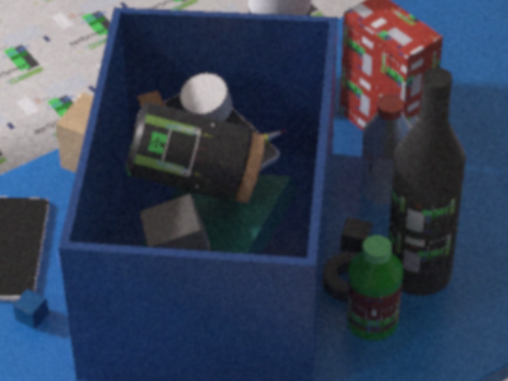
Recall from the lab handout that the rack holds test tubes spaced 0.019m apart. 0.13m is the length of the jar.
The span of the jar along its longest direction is 0.13m.
